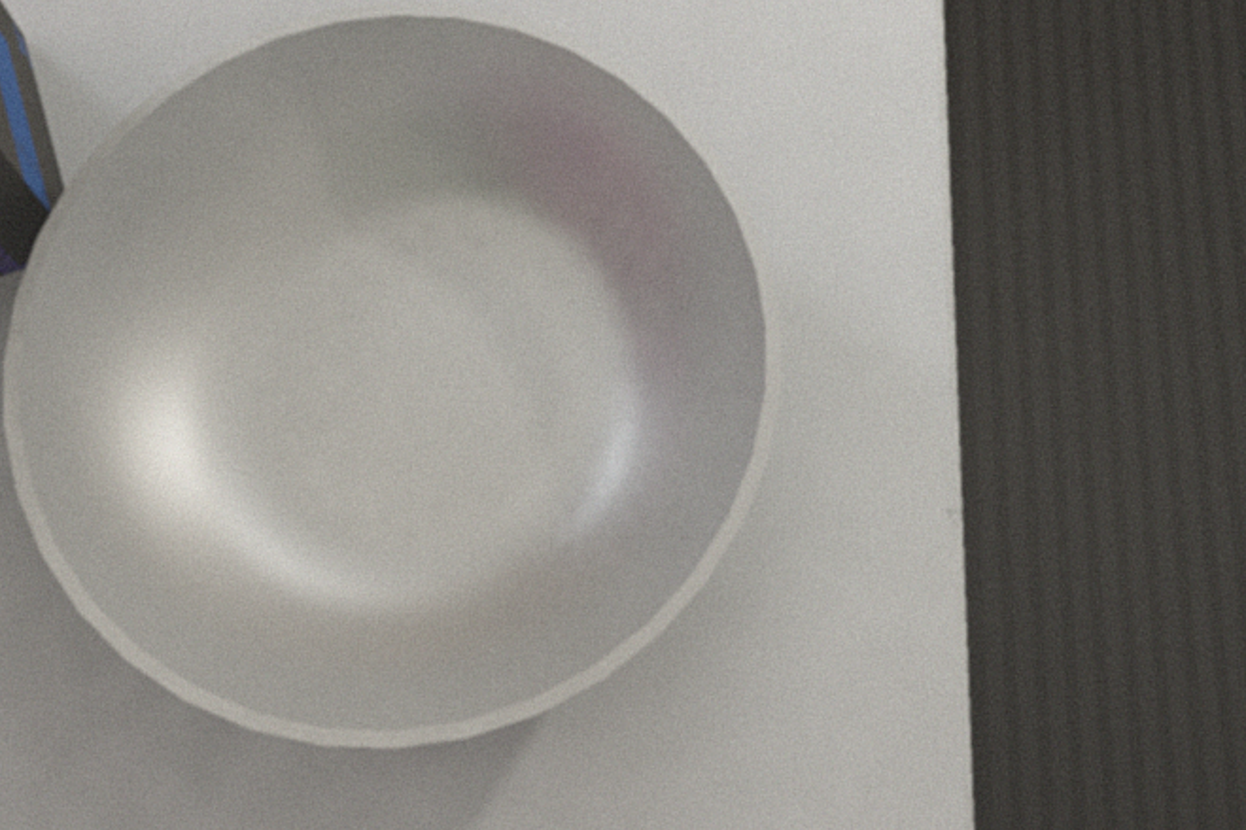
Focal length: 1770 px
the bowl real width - 15 centimeters
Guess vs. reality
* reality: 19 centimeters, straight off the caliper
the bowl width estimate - 19 centimeters
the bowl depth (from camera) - 48 centimeters
